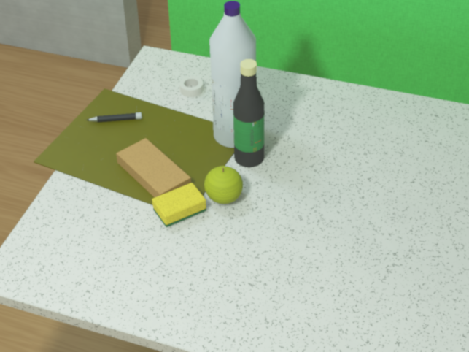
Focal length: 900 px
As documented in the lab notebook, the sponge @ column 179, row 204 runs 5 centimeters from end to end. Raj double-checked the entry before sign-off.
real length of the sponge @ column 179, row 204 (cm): 5
